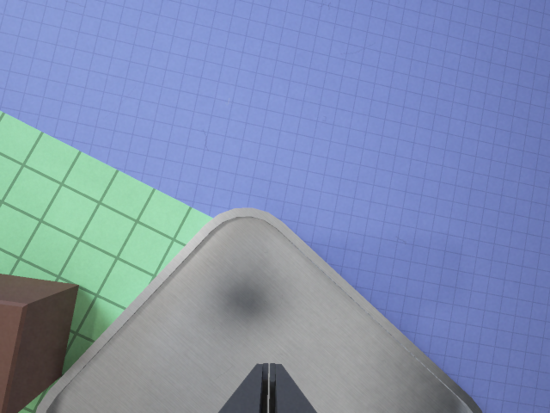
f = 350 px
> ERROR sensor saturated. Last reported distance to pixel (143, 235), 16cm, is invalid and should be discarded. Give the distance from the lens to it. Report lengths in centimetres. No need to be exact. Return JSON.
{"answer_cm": 21}
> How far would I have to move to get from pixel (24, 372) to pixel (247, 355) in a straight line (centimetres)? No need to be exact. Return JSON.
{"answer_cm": 11}
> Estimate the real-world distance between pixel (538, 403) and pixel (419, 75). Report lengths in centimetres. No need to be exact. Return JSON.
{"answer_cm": 23}
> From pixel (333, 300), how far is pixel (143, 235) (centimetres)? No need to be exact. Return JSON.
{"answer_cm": 12}
